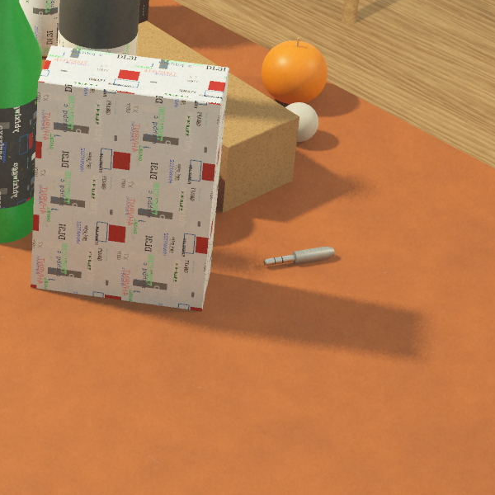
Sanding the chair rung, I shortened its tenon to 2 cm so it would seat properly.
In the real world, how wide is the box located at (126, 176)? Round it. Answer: 16 cm.
